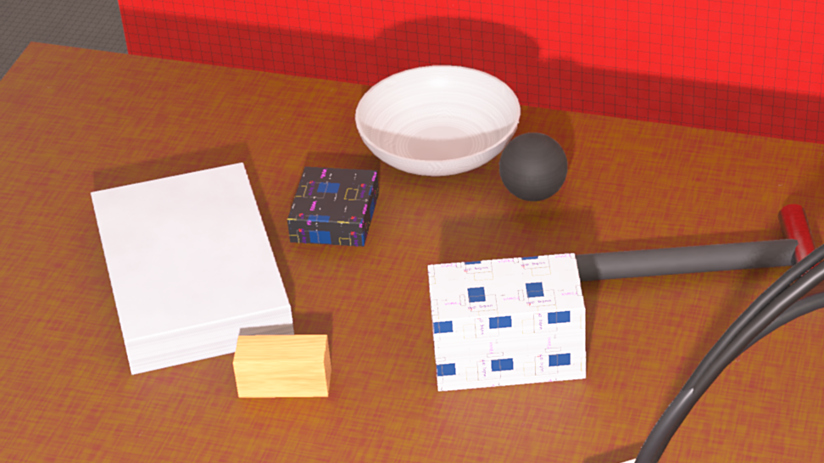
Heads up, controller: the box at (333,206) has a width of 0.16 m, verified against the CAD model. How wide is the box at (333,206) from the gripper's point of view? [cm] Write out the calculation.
Physical size ~ 16.0 cm, as given
So the width is 16.0 cm.
